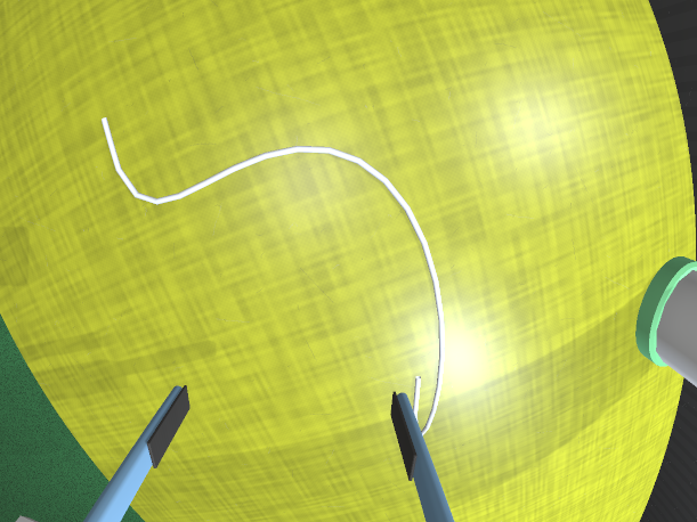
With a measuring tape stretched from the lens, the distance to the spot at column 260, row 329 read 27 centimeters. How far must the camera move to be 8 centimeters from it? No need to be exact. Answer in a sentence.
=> It works out to 19 centimeters.
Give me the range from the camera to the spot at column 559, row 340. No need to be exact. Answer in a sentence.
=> The spot at column 559, row 340 has a depth from the camera of 30 centimeters.
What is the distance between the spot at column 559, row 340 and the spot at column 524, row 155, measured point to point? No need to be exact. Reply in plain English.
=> Straight-line distance, the spot at column 559, row 340 to the spot at column 524, row 155: 16 centimeters.
